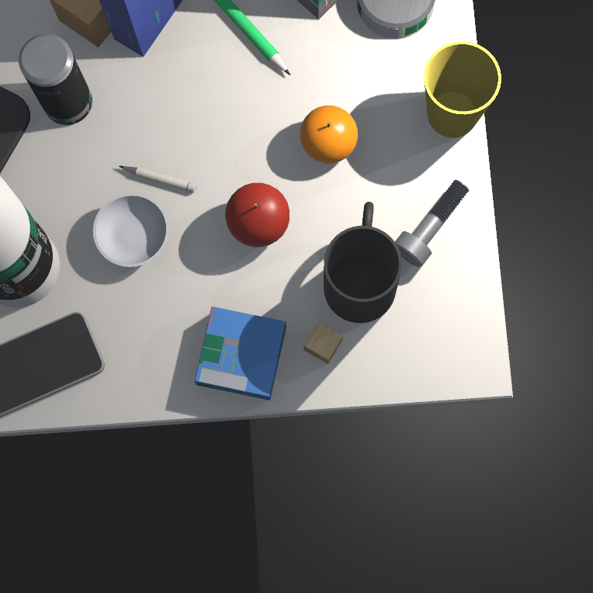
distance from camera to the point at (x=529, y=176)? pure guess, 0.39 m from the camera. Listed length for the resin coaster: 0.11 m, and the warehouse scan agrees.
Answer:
Approximately 2.39 m.
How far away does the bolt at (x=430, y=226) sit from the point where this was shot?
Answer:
Approximately 1.45 m.
